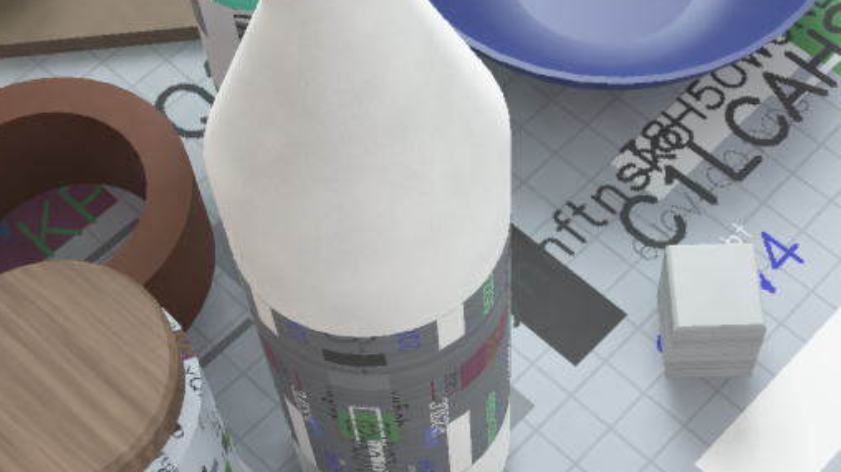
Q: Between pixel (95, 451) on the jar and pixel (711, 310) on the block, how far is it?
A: 21.8 cm.
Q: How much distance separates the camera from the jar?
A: 38.2 cm.
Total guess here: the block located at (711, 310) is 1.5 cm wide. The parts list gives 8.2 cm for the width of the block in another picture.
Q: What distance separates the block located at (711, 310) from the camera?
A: 50.1 cm.
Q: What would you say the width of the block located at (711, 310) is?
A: 3.8 cm.
